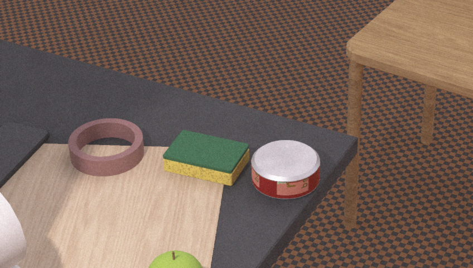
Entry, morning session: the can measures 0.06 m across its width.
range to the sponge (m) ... 0.97
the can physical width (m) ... 0.06
